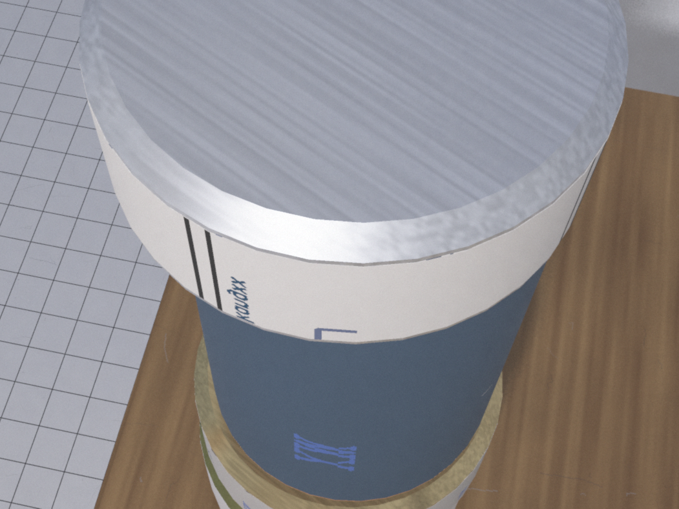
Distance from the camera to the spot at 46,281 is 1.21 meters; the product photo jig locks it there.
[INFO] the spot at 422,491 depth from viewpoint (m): 0.29
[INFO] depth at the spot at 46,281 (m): 1.21
